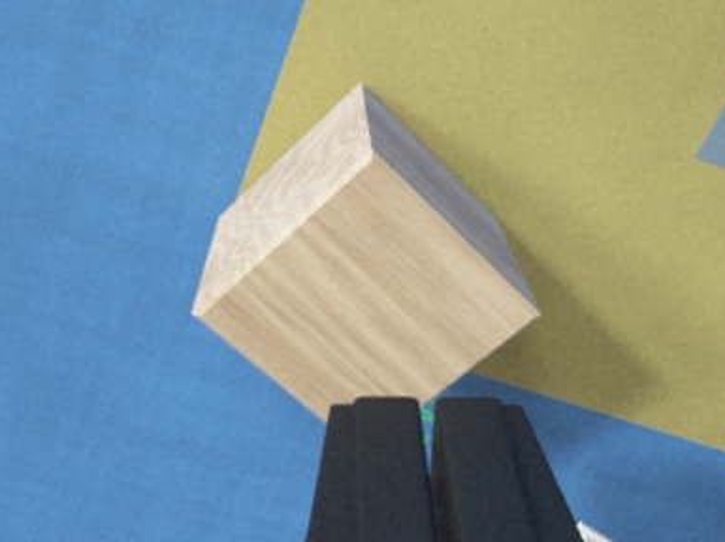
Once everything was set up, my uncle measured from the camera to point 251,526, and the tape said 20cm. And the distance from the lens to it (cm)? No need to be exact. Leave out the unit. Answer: 20
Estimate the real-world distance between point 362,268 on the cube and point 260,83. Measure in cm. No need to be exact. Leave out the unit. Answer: 5
